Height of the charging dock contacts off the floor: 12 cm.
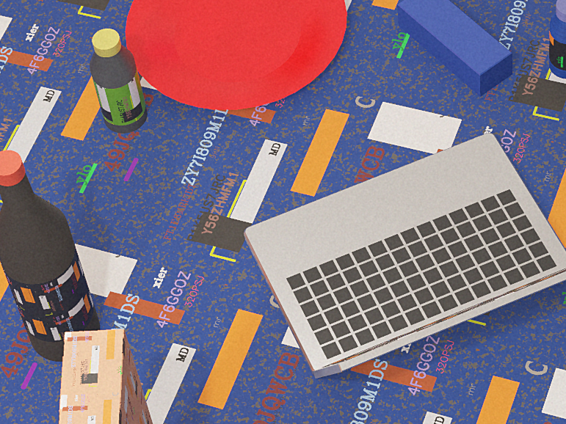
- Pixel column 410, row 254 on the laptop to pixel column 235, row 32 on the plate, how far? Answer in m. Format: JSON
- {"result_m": 0.38}
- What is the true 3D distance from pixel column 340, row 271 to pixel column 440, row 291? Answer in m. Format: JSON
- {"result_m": 0.11}
